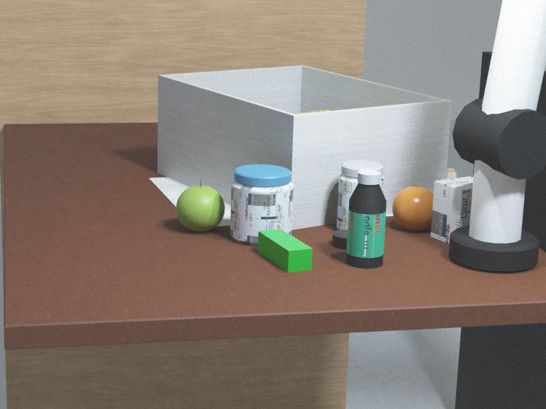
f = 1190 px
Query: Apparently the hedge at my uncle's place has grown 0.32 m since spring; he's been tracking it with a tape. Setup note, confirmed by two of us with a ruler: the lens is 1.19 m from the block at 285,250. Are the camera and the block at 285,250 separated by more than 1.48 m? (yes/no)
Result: no
